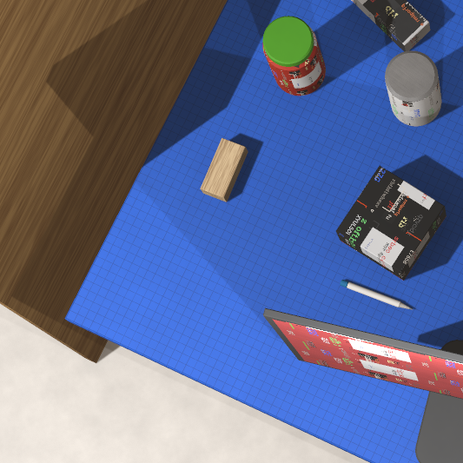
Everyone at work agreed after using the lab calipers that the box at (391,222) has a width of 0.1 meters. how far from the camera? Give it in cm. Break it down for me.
True span = 10.0 cm (from the question)
Opposite edges: (356, 200), (426, 245)
Apparent span = √((426 - 356)² + (245 - 200)²) = 83 px
Focal length ≈ 1880 px
Distance from the camera = focal length · true span / apparent span = 1880 · 10.0 / 83 = 226.5 cm
